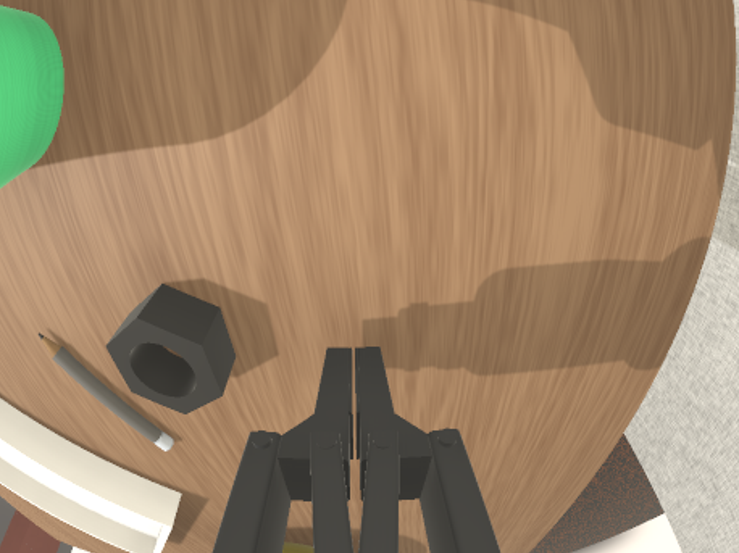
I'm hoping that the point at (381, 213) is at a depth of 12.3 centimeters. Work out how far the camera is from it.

10.3 centimeters

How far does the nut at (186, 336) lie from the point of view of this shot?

9.8 centimeters

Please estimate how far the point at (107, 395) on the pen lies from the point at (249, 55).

15.3 centimeters

